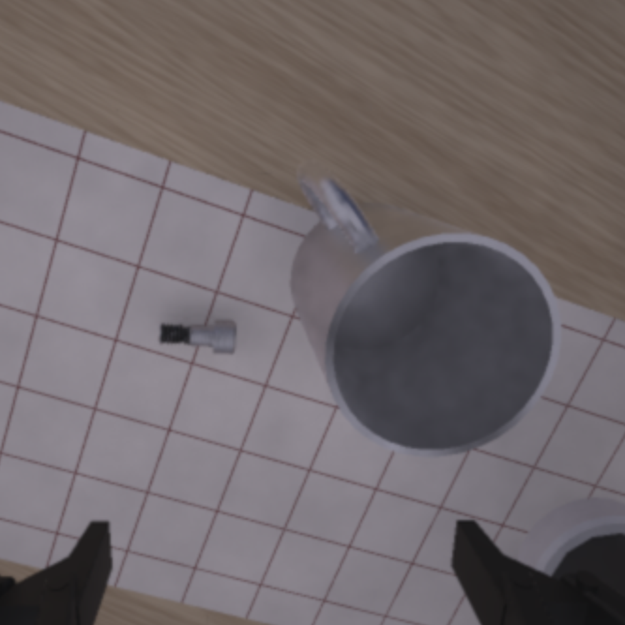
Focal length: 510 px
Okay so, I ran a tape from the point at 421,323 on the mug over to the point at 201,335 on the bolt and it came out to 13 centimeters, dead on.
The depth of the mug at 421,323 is 31 centimeters.
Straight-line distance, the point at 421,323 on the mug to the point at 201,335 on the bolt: 13 centimeters.
